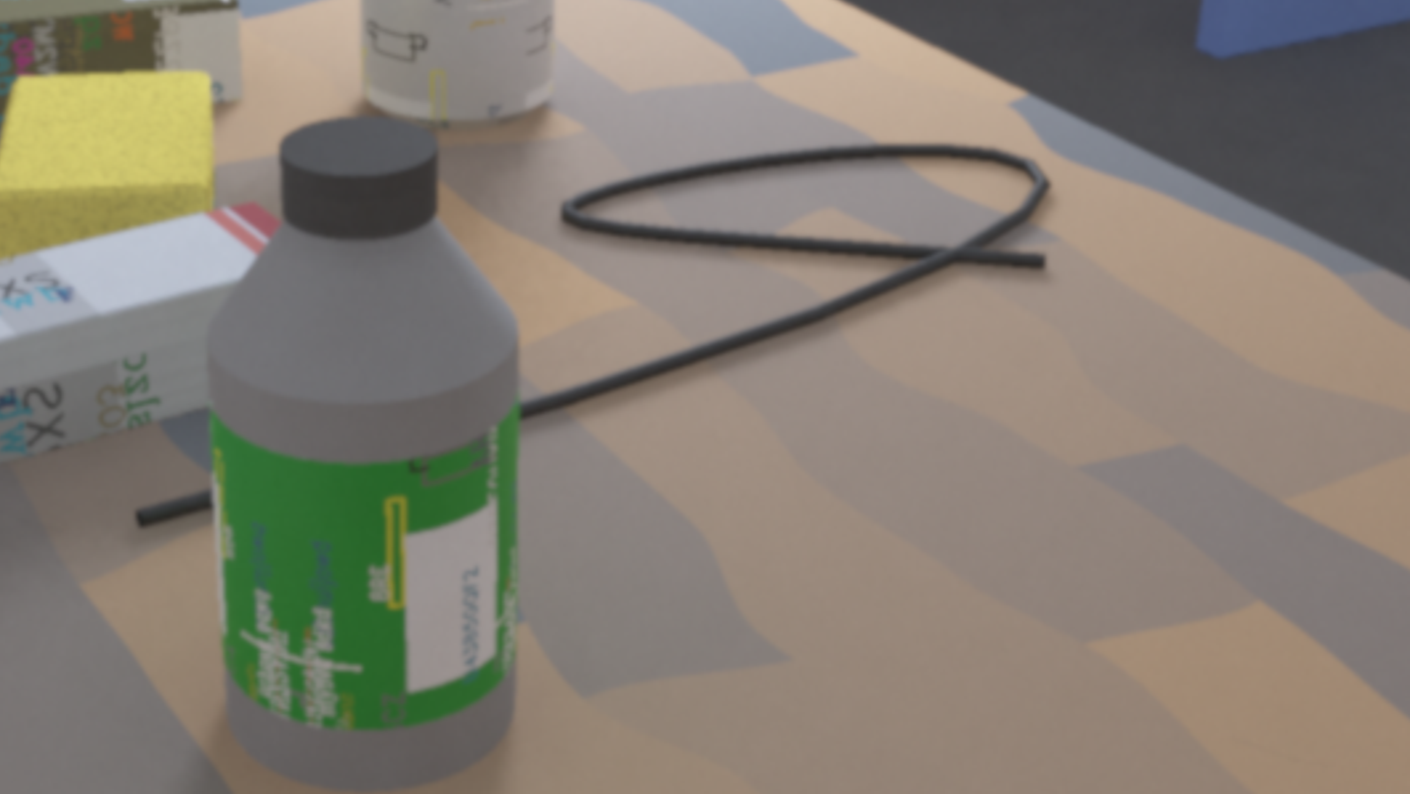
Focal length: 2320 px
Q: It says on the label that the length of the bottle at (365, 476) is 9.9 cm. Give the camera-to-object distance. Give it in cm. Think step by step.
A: Physical size = 9.9 cm (your figure)
Edge pixels: (362, 118), (362, 790)
Apparent size = 790 − 118 = 672 px
Depth = focal length × physical size / apparent size = 2320 × 9.9 / 672 = 34.2 cm
